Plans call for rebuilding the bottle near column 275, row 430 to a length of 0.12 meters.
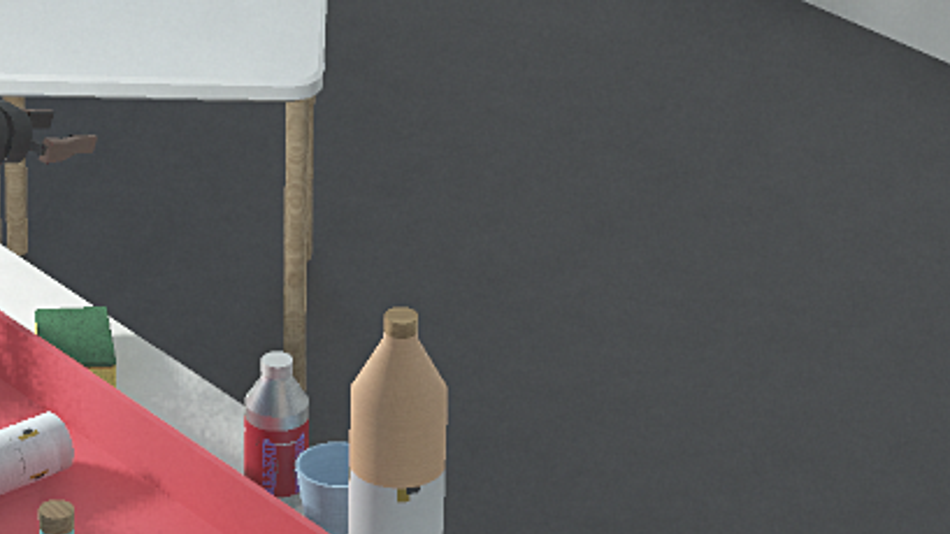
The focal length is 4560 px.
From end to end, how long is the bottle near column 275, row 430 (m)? 0.14
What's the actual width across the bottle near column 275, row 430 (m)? 0.06
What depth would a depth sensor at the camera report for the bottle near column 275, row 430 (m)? 4.36
